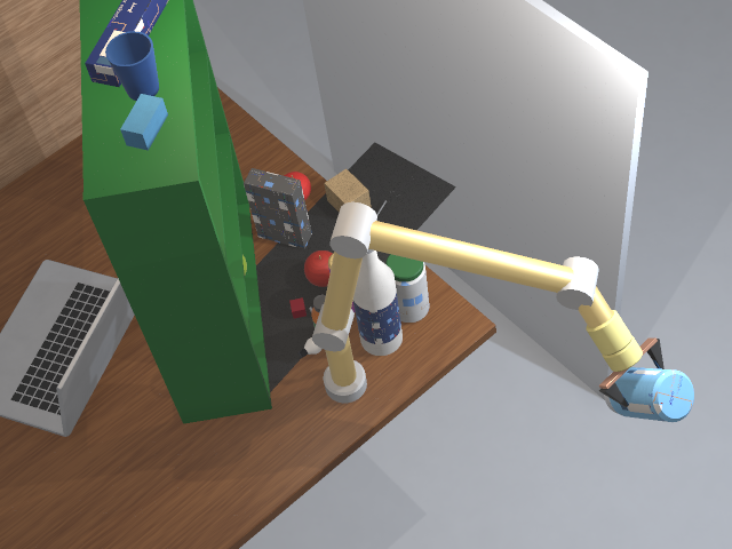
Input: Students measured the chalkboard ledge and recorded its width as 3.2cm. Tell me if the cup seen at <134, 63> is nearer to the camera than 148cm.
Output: No
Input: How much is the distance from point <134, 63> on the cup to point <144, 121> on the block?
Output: About 8cm
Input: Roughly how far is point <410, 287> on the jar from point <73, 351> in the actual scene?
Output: About 63cm
